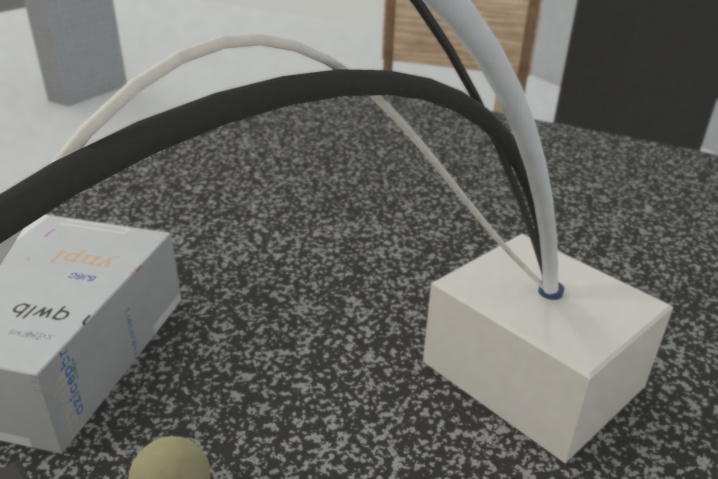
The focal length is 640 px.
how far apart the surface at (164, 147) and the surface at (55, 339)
roughly 263 mm
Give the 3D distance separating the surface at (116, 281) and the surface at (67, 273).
roughly 37 mm
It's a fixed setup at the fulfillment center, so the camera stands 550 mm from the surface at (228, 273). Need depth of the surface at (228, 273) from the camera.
550 mm
